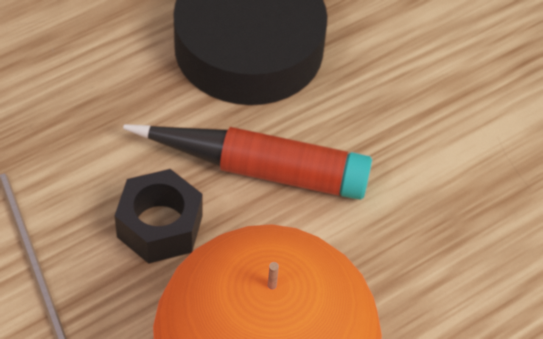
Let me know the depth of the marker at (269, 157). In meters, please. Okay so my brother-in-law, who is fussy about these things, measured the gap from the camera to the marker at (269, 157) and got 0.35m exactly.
0.35
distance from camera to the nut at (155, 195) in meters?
0.35
